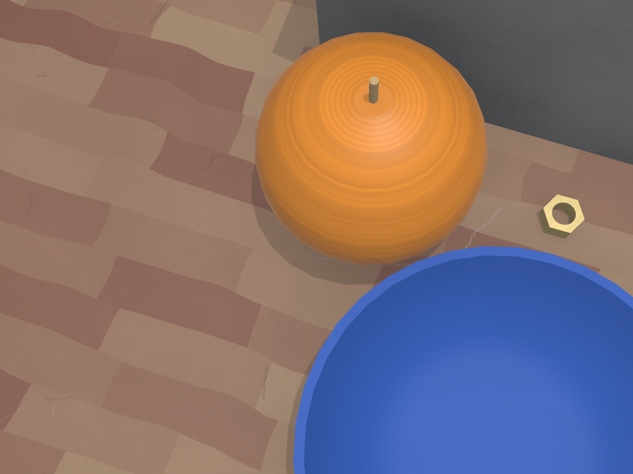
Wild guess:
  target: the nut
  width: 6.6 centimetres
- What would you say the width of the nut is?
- I'd say 1.6 centimetres.
